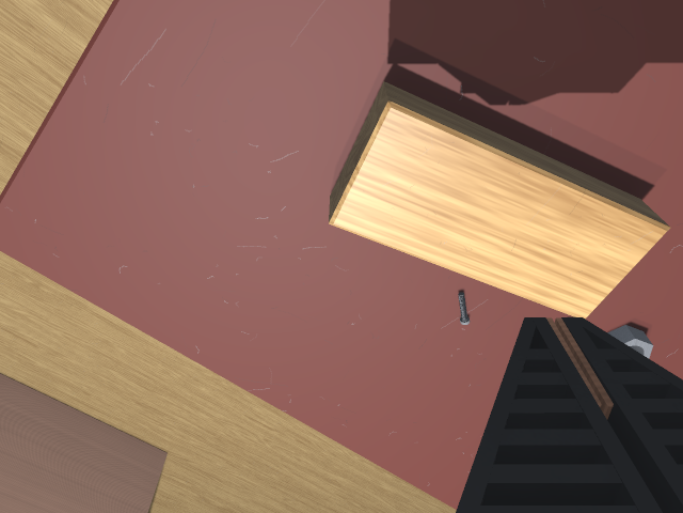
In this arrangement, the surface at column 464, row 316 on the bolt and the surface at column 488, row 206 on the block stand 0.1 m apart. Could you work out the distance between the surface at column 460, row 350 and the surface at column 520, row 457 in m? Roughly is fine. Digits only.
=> 0.24
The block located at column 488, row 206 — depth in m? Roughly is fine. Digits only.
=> 0.24
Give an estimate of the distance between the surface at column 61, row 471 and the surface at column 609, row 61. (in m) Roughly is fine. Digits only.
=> 1.89
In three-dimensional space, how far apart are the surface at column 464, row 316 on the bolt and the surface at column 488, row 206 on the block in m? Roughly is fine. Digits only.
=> 0.1
